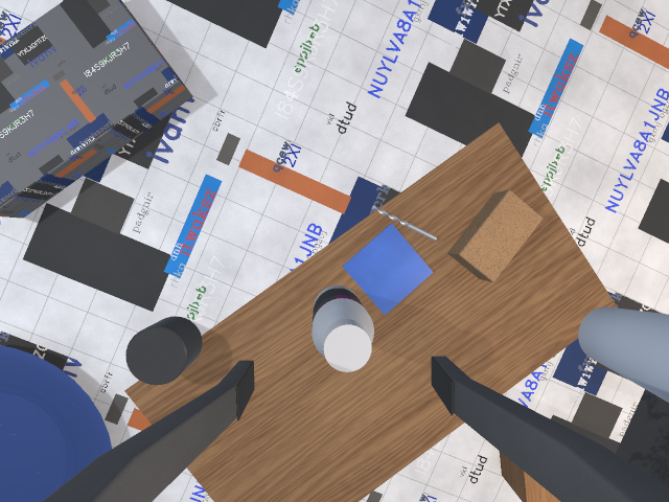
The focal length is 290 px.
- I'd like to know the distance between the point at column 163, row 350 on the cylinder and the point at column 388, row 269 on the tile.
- Roughly 209 mm.
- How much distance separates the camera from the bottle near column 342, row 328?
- The camera is 178 mm from the bottle near column 342, row 328.
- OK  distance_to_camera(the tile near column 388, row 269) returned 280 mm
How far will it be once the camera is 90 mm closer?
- Going by the figure you gave, it's 190 mm.
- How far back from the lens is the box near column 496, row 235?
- Depth: 263 mm.
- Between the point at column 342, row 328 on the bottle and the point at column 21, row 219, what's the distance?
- I get 310 mm.
